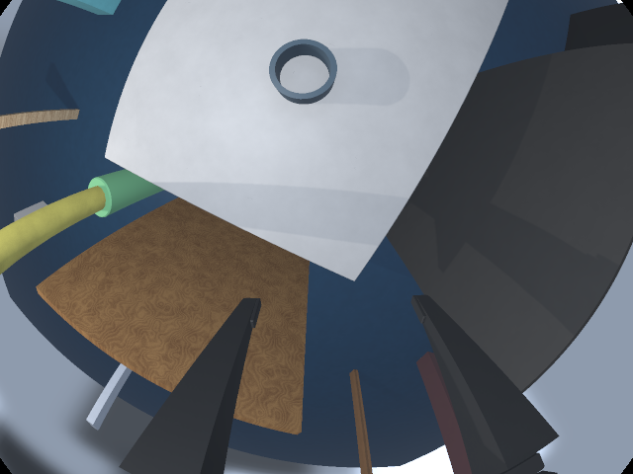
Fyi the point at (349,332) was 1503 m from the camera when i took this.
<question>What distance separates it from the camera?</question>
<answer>That 1503 m doesn't fit this picture. I'd estimate 1503 millimetres.</answer>
